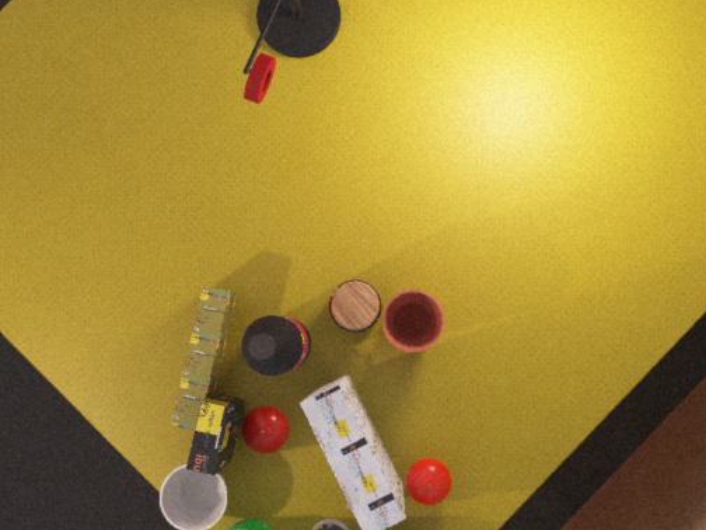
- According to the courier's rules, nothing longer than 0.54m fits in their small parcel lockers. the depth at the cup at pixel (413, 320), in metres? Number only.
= 1.63
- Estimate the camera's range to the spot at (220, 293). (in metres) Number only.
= 1.56
